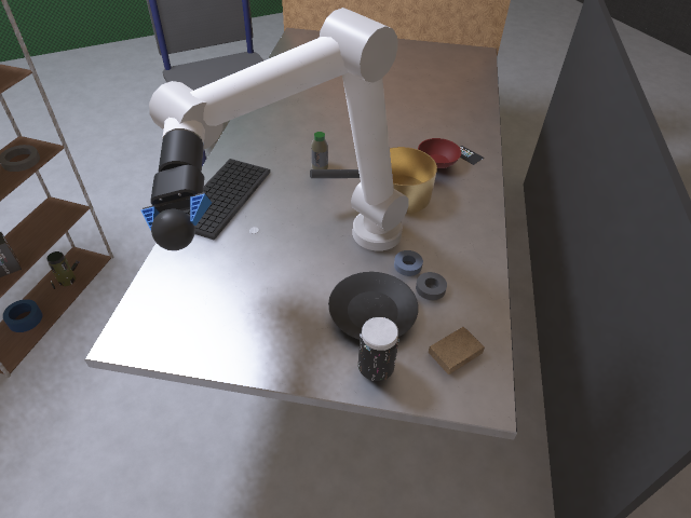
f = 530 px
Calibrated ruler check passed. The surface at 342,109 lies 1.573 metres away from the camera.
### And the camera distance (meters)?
1.573 metres.

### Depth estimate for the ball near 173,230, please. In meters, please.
0.731 metres.

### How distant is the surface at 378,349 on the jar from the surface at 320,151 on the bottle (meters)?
0.621 metres.

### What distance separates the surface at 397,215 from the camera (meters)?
1.124 metres.

